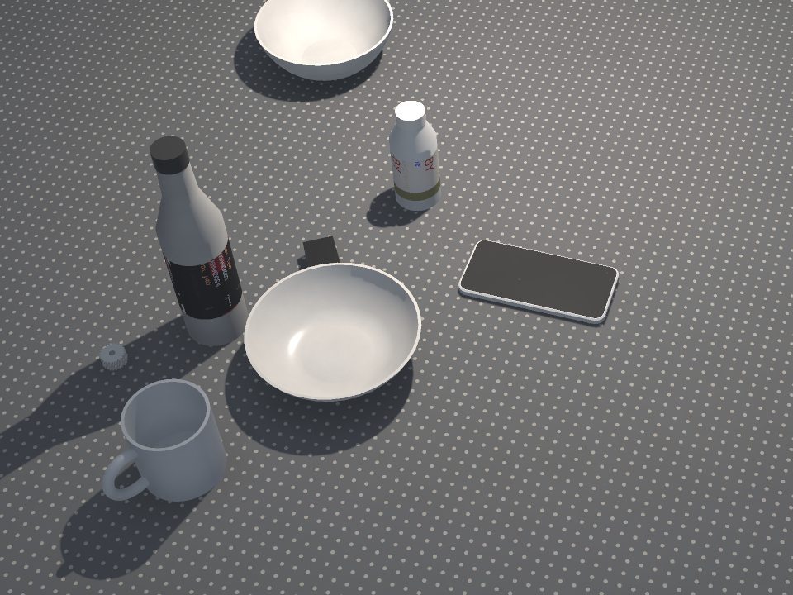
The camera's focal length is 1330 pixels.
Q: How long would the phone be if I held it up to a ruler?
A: Around 5.9 inches.
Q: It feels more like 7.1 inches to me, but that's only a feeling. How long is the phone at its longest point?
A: Around 5.9 inches.
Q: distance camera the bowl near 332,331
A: Around 50.6 inches.
